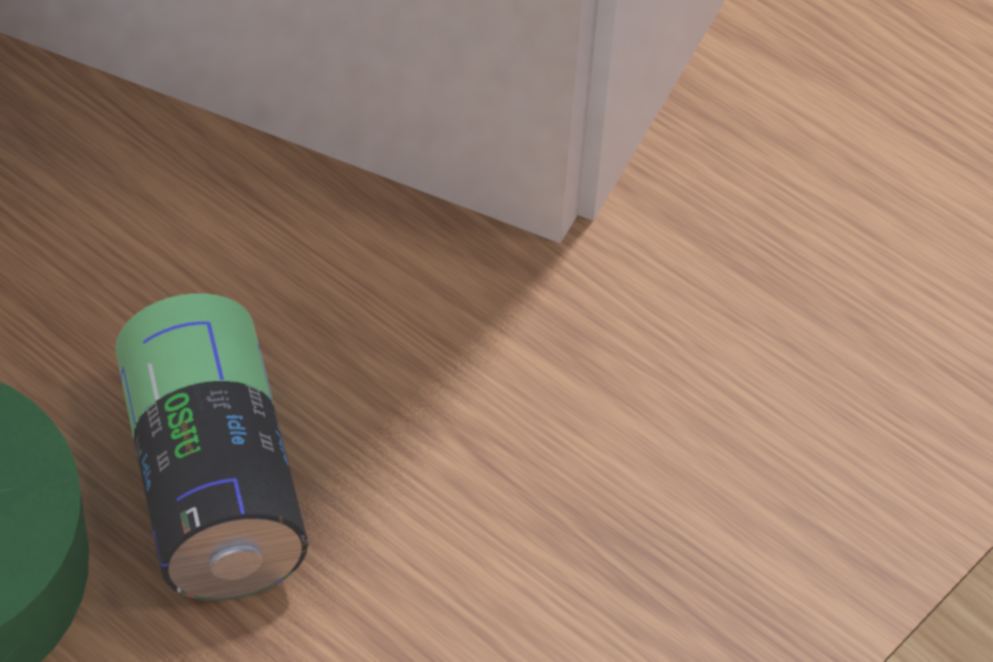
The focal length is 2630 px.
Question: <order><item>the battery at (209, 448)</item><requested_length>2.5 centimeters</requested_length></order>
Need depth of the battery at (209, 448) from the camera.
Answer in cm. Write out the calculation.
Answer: Real size ≈ 5.6 cm
Endpoints: (169, 297), (244, 596)
Size in pixels = √((244 − 169)² + (596 − 297)²) = 308 px
Distance from the camera = focal length × real size / size in pixels = 2630 × 5.6 / 308 = 47.8 cm
